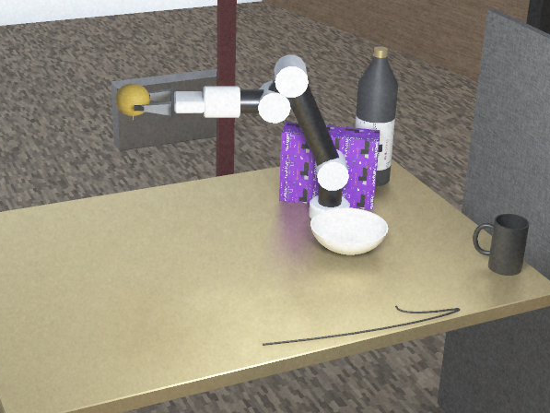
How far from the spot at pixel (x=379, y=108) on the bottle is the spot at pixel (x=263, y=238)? roughly 0.4 meters
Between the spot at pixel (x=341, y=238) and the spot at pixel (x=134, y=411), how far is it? roughly 1.12 meters
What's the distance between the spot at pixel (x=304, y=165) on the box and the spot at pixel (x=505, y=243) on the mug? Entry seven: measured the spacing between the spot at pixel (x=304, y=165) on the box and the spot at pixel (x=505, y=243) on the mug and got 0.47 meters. 0.47 meters
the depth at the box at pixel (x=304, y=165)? roughly 2.2 meters
